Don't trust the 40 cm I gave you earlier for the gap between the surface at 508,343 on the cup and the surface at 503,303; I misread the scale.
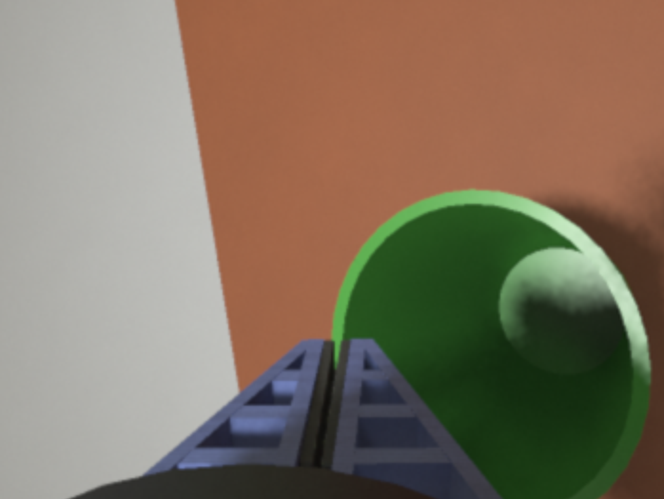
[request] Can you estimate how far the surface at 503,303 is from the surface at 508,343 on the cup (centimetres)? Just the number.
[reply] 1.4
